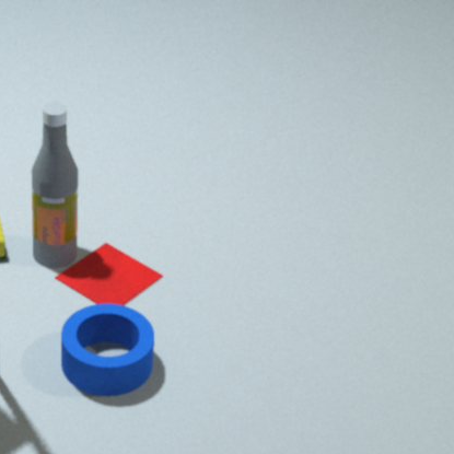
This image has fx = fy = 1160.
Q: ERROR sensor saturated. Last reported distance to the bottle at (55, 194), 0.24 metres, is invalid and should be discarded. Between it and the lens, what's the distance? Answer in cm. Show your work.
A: True span ≈ 5.7 cm
Edges: (32, 184), (77, 184)
Span in pixels = 77 - 32 = 45 px
Distance from the camera = focal length · true span / span in pixels = 1160 · 5.7 / 45 = 146.9 cm
